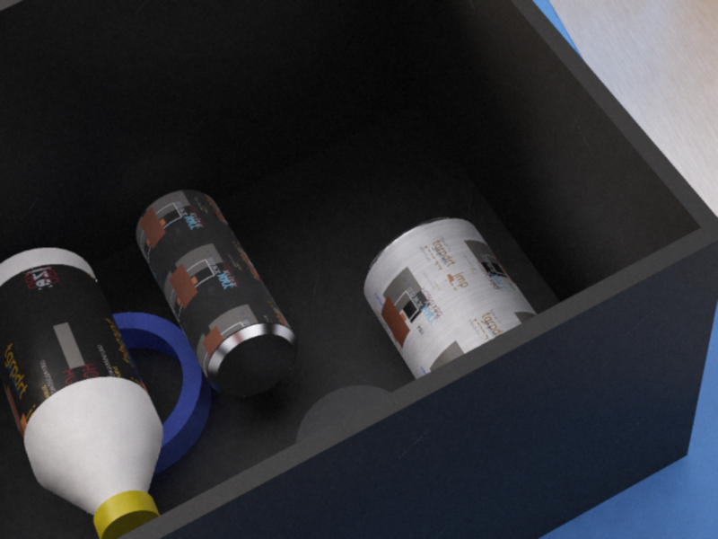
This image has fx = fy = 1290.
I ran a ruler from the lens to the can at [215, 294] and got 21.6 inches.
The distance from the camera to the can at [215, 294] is 21.6 inches.
